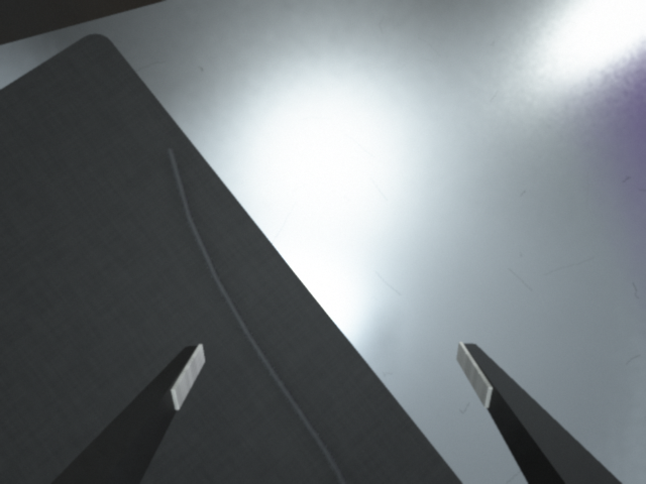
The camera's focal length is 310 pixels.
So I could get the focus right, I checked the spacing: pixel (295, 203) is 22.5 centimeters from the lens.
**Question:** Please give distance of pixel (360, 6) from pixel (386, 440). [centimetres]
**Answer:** ~32.4 centimetres

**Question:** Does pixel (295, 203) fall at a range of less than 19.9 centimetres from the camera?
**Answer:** no

